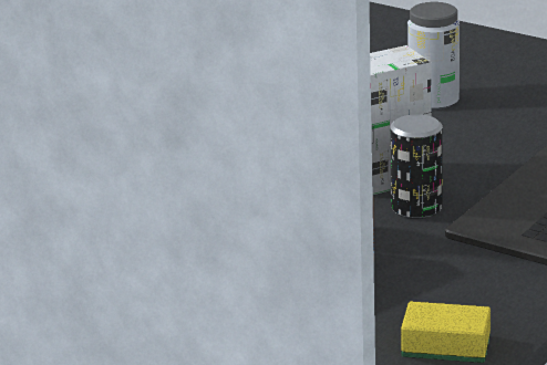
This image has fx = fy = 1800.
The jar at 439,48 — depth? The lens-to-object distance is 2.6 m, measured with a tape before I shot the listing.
2.6 m
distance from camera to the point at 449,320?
2.03 m
